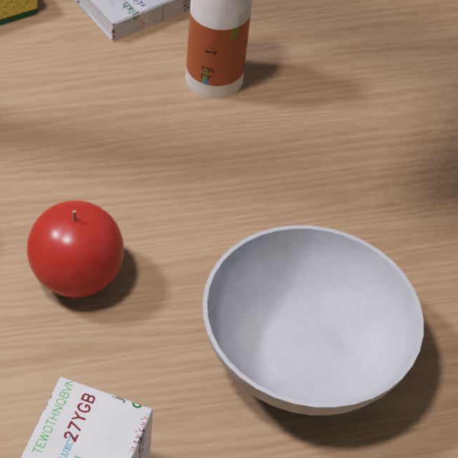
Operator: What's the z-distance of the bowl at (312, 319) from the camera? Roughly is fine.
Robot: I'd say 88 centimeters.
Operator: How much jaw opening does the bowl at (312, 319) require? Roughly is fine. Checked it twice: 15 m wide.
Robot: About 15 centimeters, going by the photo. Is 15 m a typo?
